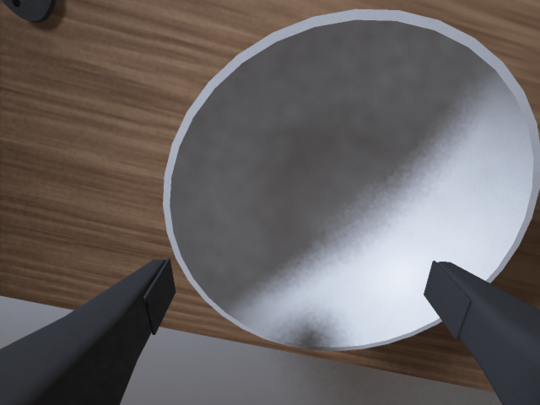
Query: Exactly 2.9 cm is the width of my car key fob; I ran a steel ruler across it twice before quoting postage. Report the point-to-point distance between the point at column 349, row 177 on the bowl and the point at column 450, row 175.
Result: 5 cm
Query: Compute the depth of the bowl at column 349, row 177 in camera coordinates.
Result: 17 cm
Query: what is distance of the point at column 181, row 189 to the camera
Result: 13 cm
